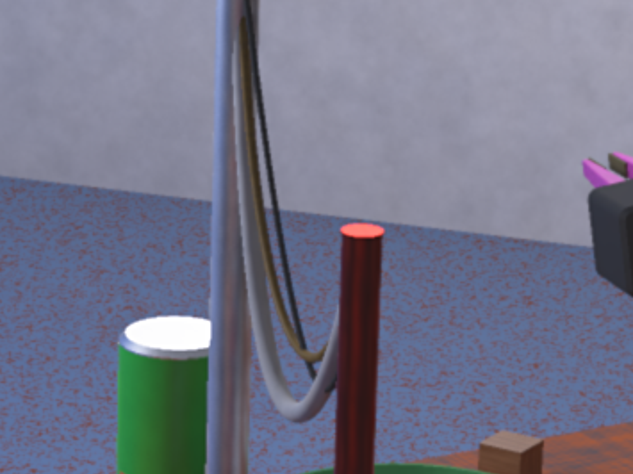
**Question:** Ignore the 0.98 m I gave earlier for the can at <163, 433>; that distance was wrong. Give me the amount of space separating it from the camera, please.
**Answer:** Around 2.05 m.

